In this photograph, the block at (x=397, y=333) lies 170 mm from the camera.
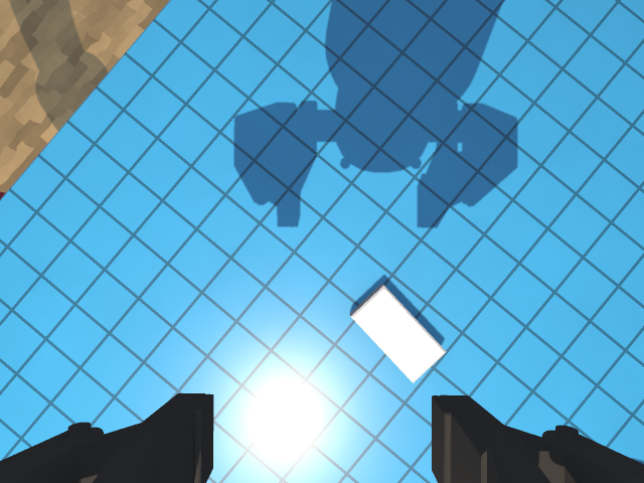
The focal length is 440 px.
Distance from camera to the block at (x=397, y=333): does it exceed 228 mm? nope
